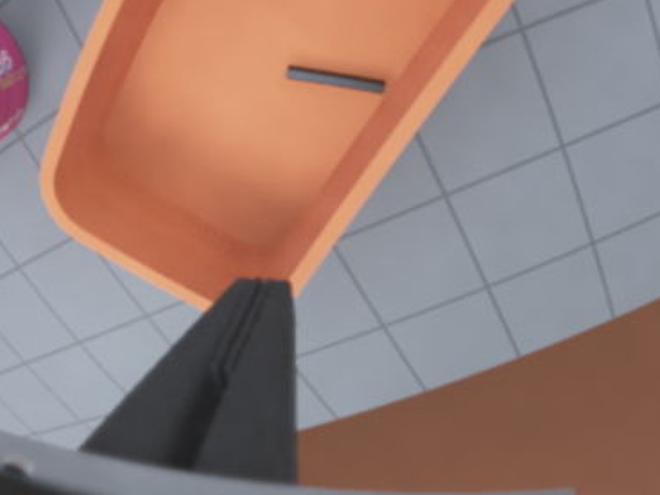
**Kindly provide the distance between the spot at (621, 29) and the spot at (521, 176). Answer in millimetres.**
83 mm

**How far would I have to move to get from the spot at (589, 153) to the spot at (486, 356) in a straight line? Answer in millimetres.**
132 mm

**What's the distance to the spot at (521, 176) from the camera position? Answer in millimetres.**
249 mm

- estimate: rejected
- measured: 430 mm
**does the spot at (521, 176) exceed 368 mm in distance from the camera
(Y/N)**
Y

